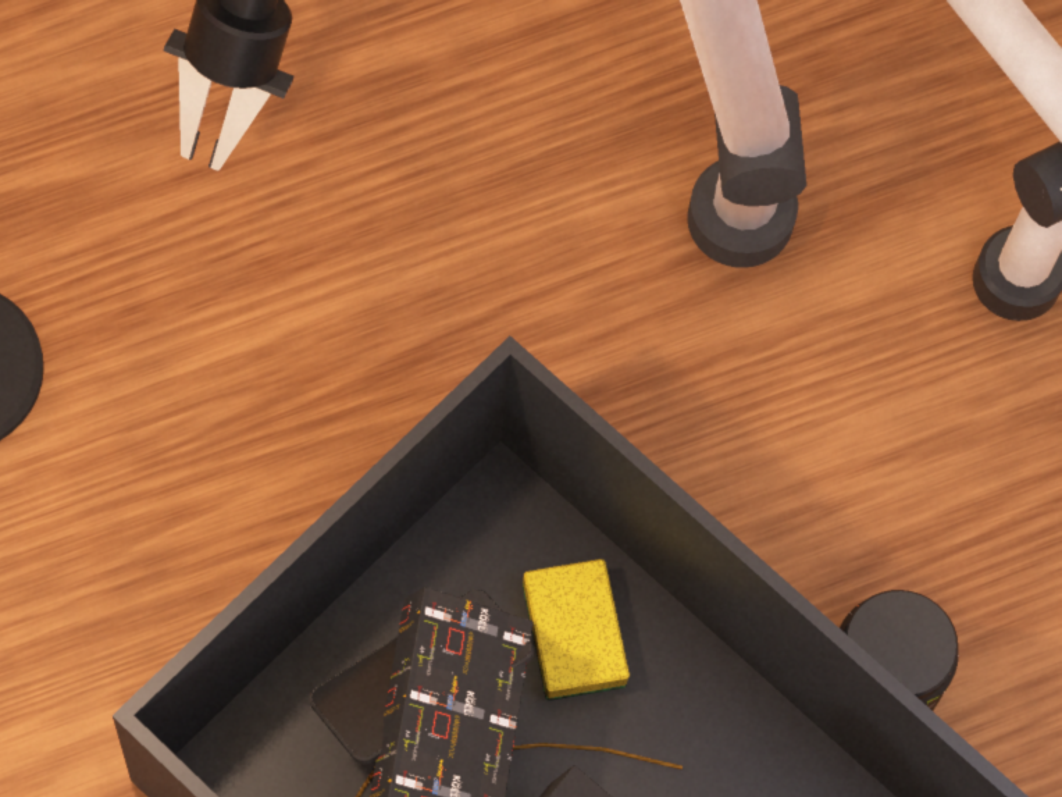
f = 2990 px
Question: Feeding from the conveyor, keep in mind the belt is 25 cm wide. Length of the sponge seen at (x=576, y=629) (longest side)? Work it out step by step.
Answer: Distance ≈ 223.6 cm
Edge pixels: (562, 567), (588, 692)
Span in the image = sqrt((588 - 562)^2 + (692 - 567)^2) = 128 px
Physical span = distance * span in the image / focal length = 223.6 * 128 / 2990 = 9.6 cm
